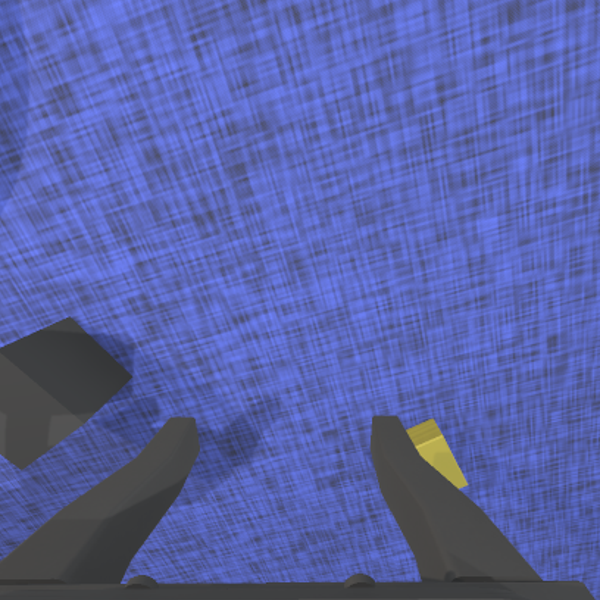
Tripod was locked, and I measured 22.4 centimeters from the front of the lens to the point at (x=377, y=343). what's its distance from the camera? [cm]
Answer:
22.4 cm
